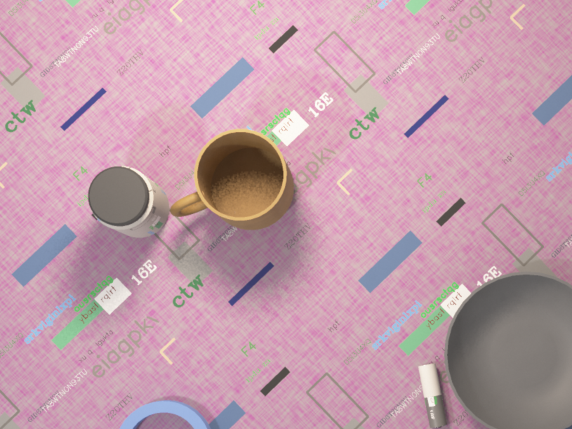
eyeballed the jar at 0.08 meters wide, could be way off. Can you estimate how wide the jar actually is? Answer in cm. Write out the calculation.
Distance from the camera ≈ 133.2 cm
Edge pixels: (111, 227), (145, 176)
Span in the image = √((145 - 111)² + (227 - 176)²) = 61 px
Focal length ≈ 1390 px
Physical span = distance from the camera × span in the image / focal length = 133.2 × 61 / 1390 = 5.8 cm
